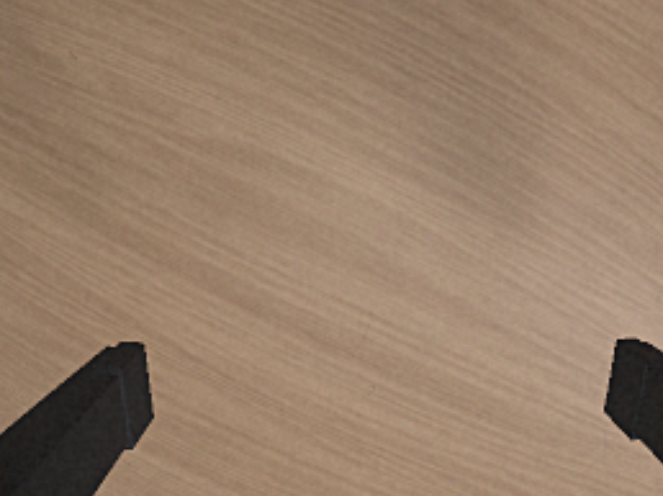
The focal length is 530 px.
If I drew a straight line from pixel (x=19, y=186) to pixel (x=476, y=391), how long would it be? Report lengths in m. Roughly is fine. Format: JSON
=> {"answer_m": 0.17}
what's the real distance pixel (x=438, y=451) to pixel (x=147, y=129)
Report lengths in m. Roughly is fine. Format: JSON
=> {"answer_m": 0.15}
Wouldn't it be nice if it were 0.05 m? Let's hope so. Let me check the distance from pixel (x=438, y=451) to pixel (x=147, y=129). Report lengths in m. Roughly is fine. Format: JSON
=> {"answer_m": 0.15}
